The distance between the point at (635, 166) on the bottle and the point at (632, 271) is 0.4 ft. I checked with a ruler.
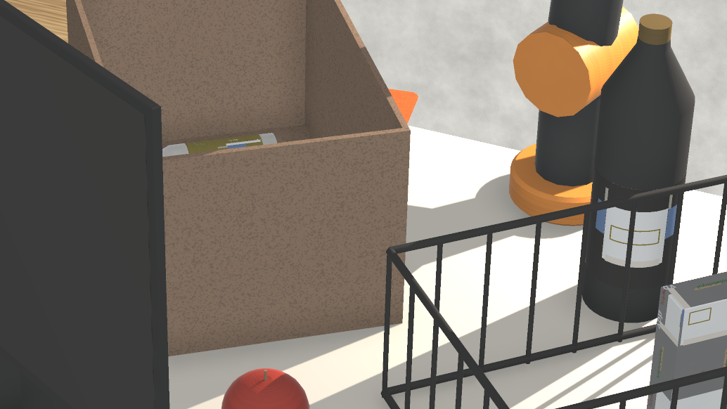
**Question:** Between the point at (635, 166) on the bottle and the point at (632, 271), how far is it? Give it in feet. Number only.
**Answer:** 0.4

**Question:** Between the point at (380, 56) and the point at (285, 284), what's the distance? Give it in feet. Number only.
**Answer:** 2.8

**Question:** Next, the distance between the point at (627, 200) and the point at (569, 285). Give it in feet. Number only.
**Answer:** 0.7

